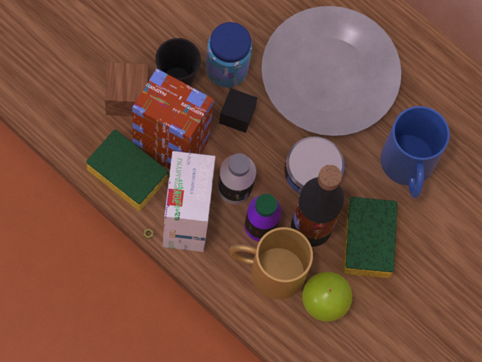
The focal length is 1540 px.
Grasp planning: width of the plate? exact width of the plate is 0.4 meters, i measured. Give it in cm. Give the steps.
Actual size ~ 40.0 cm, as given
There's nothing to calculate: the width is 40.0 cm.
